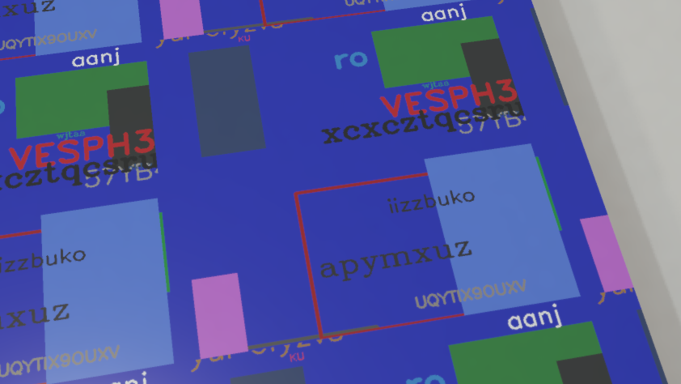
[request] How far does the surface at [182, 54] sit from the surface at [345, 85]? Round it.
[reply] 4 centimeters.
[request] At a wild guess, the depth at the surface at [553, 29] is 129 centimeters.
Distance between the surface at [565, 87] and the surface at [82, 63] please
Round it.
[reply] 12 centimeters.
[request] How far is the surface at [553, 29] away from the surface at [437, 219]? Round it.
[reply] 8 centimeters.
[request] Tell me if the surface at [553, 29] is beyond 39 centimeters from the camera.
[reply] No.
